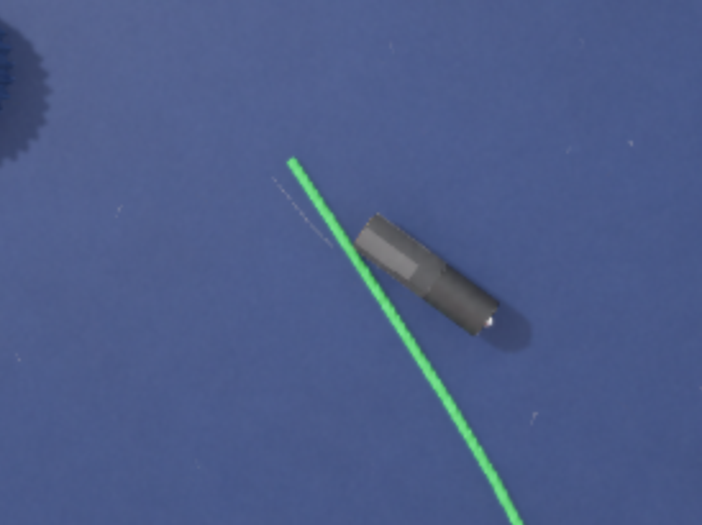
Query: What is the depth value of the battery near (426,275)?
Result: approximately 368mm
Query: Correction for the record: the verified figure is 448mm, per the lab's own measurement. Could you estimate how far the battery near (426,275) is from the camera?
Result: 448mm
